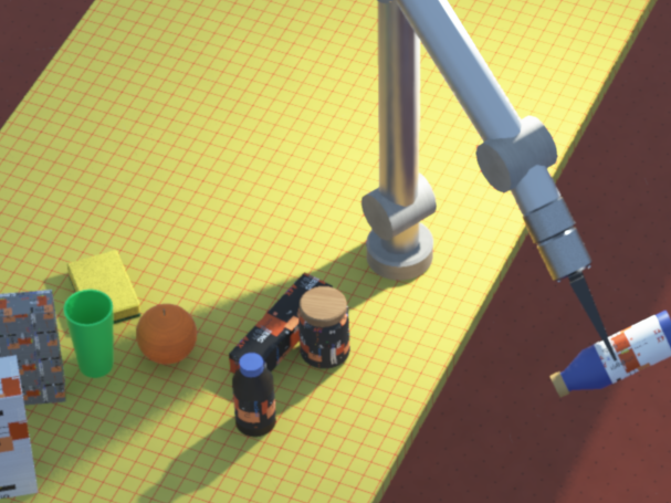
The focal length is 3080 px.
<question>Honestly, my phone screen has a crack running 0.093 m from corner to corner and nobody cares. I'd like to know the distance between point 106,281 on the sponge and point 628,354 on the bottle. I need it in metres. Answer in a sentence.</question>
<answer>That's roughly 0.77 m.</answer>
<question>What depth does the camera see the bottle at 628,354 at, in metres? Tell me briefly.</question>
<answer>3.82 m from the camera.</answer>
